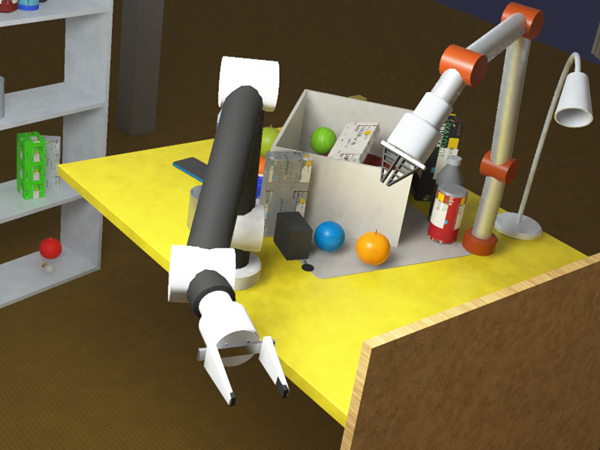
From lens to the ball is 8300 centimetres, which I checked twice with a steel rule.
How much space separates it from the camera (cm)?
It looks closer to 188 centimetres, so I'd double-check that 8300 centimetres.

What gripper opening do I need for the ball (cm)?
Looks like 6 centimetres.

